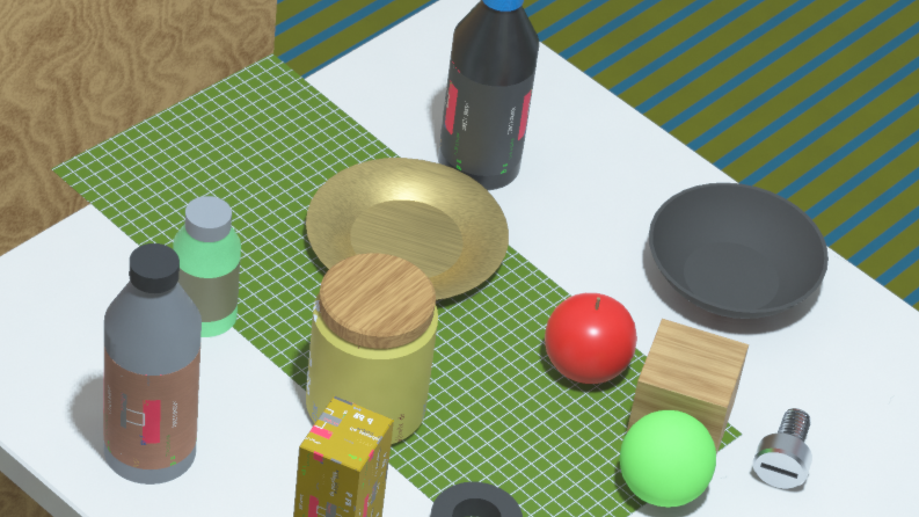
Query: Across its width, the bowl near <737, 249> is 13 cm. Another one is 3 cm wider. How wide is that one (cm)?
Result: 16 cm.
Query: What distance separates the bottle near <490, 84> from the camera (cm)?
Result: ~198 cm.
